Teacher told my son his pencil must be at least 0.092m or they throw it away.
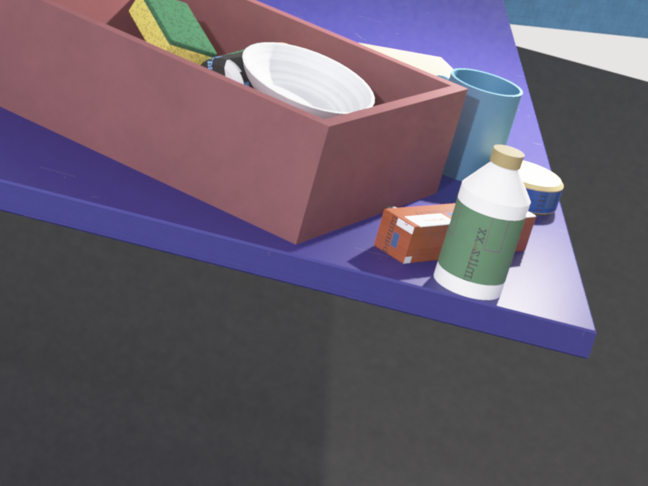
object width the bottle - 0.07m
